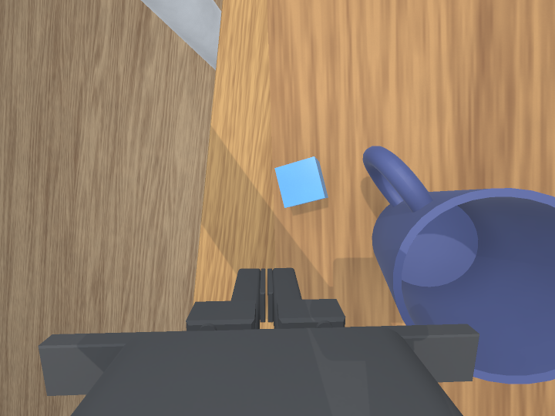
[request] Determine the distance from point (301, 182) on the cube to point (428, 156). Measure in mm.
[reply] about 91 millimeters
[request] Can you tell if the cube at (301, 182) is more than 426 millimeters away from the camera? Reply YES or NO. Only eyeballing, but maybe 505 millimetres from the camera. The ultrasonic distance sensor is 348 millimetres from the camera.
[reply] NO
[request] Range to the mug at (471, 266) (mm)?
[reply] about 176 millimeters
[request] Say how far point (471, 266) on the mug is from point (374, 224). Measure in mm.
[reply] about 66 millimeters
